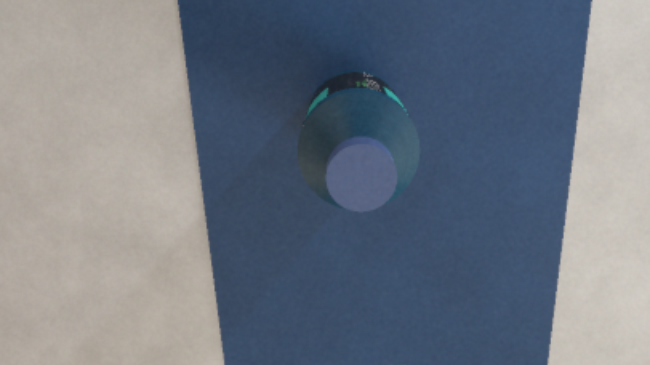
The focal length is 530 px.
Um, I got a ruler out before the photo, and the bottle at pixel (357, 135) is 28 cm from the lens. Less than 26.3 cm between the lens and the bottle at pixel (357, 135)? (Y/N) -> N
